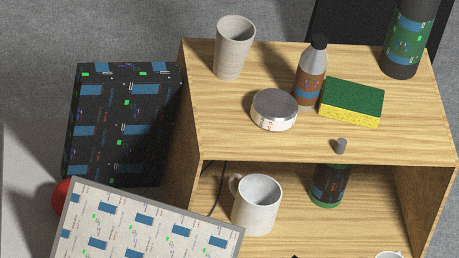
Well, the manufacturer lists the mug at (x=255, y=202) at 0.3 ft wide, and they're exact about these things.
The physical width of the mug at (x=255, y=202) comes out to 0.3 ft.
